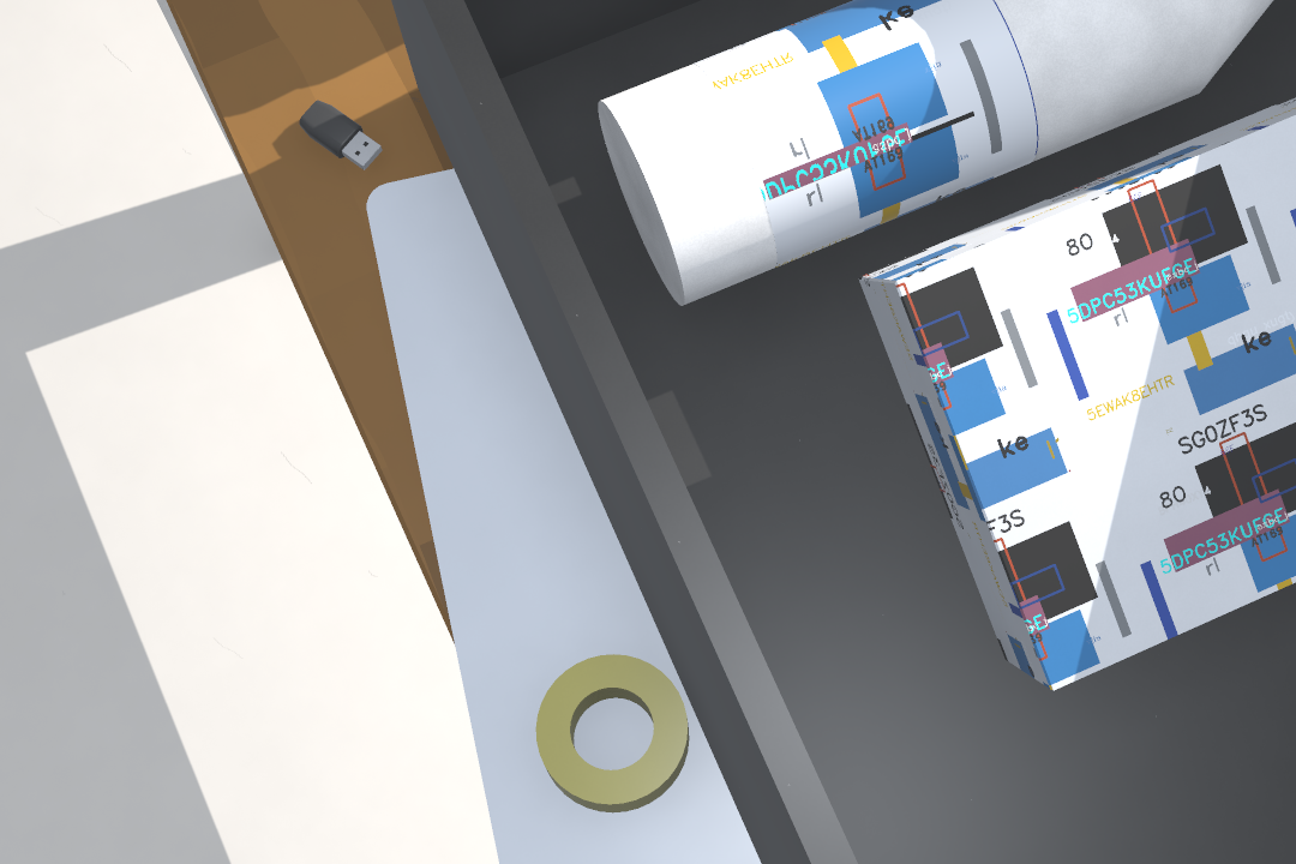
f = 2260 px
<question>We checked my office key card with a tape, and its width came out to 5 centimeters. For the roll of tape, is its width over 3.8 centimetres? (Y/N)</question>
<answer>Y.</answer>
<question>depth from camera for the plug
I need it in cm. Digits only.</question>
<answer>95.3</answer>
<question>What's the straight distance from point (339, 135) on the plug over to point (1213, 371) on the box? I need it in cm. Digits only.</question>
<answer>38.1</answer>
